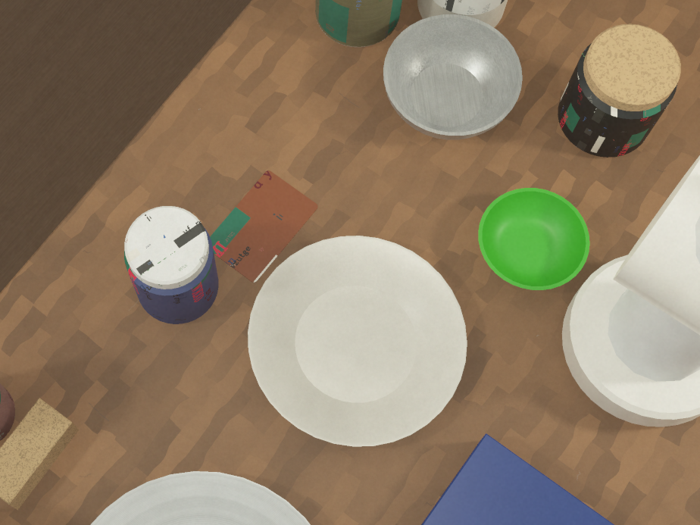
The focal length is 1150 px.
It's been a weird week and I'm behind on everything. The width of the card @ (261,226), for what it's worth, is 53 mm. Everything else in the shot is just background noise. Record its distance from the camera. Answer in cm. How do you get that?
Physical span ≈ 5.3 cm, as given
Edges: (237, 205), (286, 246)
Apparent span = √((286 − 237)² + (246 − 205)²) = 64 px
Depth = focal length × physical span / apparent span = 1150 × 5.3 / 64 = 95.2 cm
